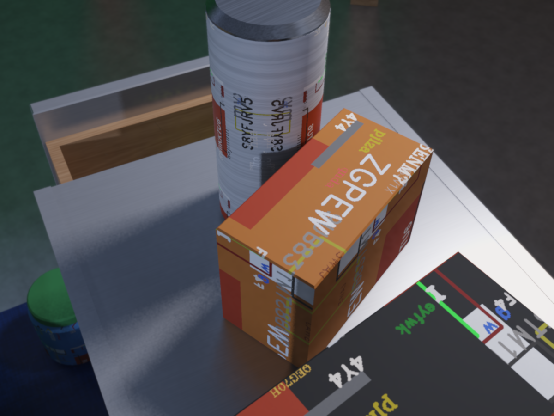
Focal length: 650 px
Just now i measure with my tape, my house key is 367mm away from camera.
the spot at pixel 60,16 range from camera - 2994mm
